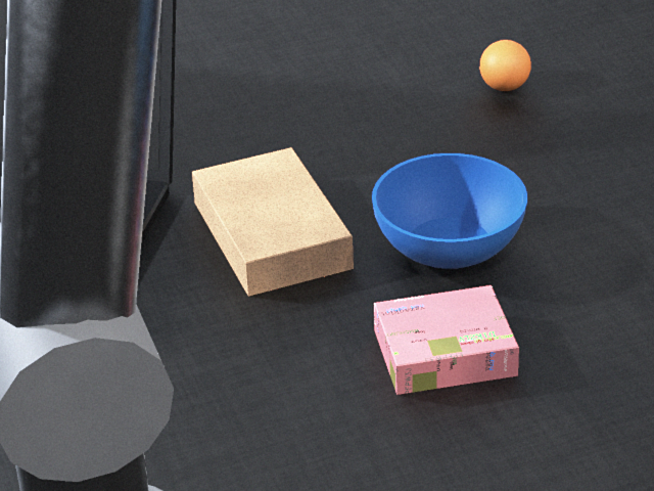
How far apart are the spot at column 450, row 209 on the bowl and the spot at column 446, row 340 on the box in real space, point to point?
My estimate is 17.9 cm.
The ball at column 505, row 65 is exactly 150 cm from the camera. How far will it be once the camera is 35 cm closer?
That comes to 115 cm.
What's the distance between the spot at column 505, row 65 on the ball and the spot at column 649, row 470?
It comes to 45.7 cm.
